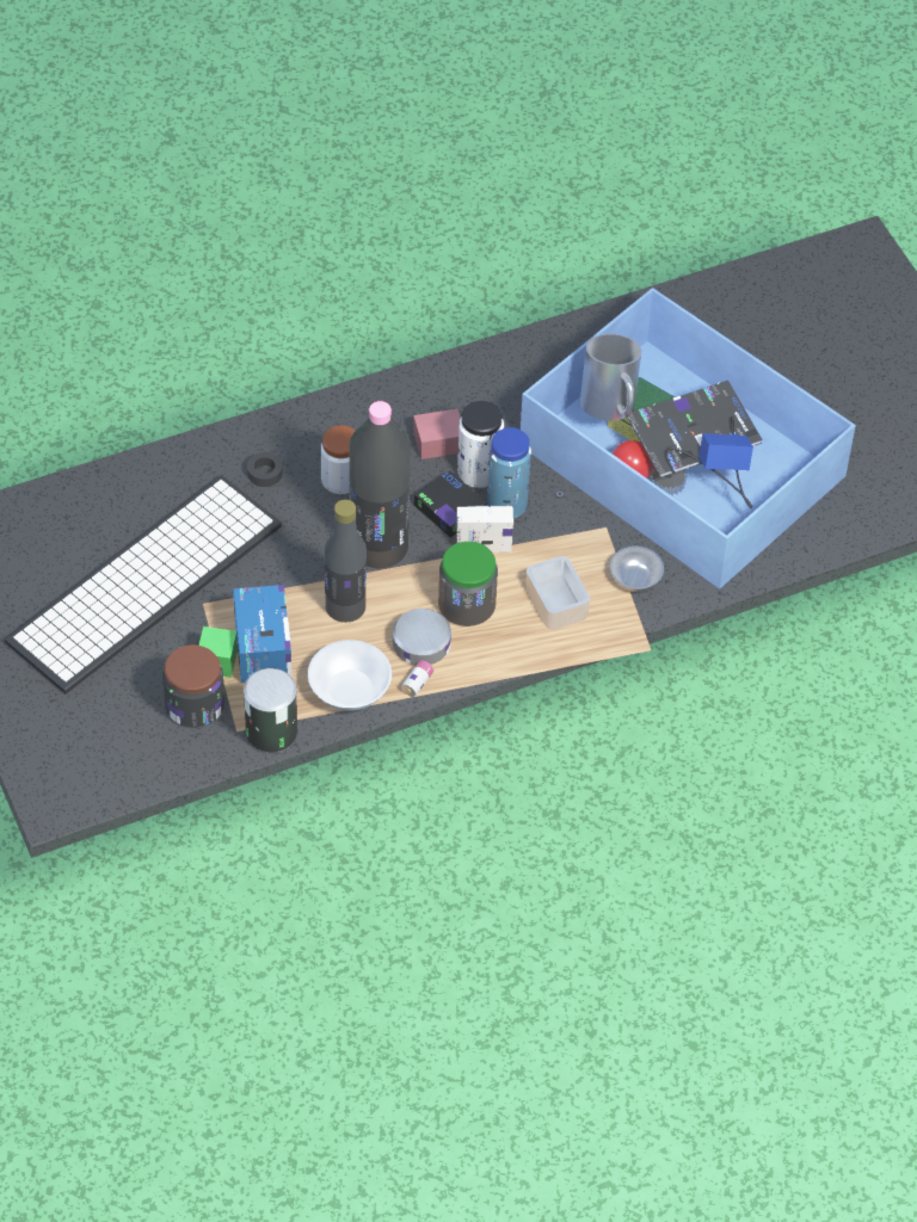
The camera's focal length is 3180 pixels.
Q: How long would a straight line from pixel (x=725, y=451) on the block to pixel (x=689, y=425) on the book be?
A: 0.1 m
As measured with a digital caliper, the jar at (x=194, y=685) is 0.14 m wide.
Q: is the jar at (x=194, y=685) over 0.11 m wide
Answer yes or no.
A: yes
